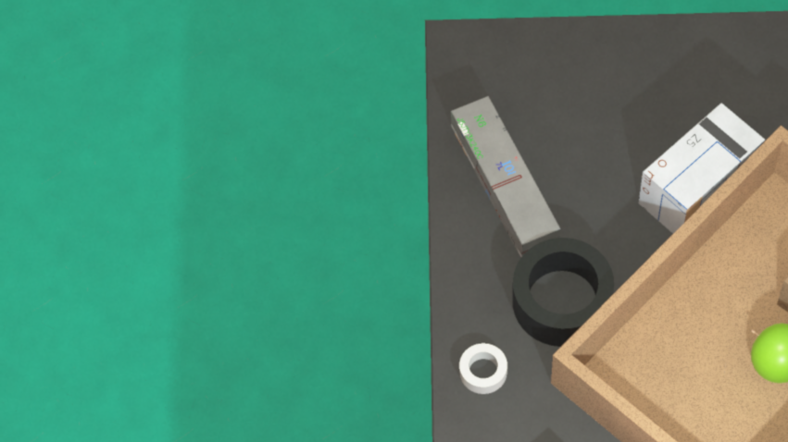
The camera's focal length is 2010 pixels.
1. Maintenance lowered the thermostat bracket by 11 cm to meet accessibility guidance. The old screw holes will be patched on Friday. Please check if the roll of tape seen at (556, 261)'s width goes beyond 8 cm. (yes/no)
Yes.
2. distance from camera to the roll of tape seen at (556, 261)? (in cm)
Maybe 222 cm.
